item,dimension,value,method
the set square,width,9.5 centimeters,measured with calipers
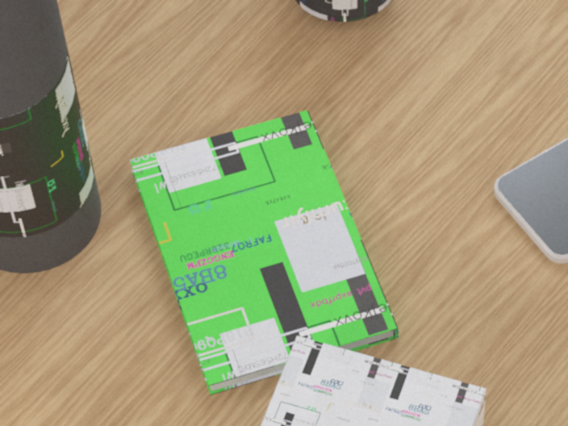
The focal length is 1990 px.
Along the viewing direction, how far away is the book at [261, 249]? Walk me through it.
True size: about 11.7 cm
Edges: (171, 281), (351, 218)
Size in pixels = sqrt((351 - 171)^2 + (281 - 218)^2) = 191 px
Distance from the camera = focal length * true size / size in pixels = 1990 * 11.7 / 191 = 121.9 cm
